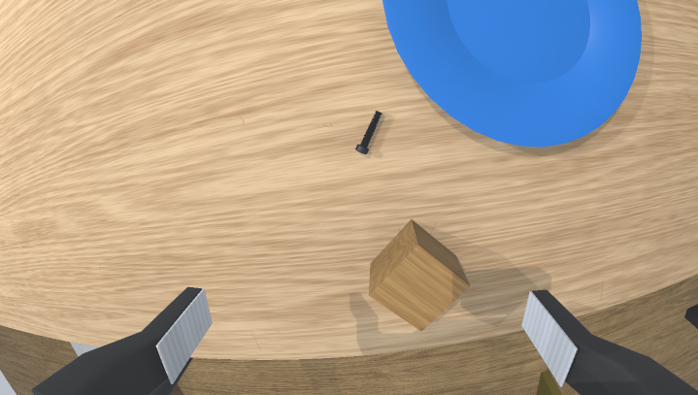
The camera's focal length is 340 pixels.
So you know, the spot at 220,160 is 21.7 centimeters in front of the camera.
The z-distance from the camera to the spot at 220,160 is 21.7 centimeters.
